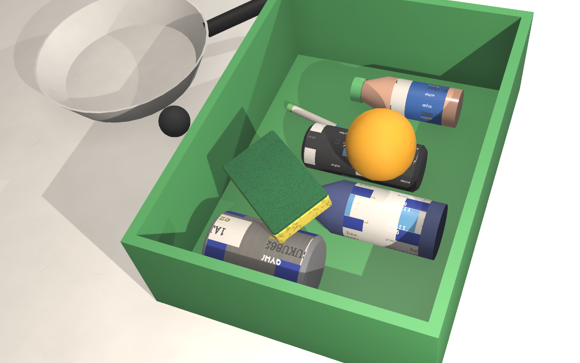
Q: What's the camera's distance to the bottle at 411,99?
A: ~810 millimetres
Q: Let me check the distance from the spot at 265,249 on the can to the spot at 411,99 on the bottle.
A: ~268 millimetres
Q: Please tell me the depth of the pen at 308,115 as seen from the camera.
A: ~858 millimetres
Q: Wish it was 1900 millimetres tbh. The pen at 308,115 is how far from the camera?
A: ~858 millimetres
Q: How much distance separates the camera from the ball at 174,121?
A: ~852 millimetres
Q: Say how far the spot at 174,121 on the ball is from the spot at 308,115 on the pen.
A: ~165 millimetres
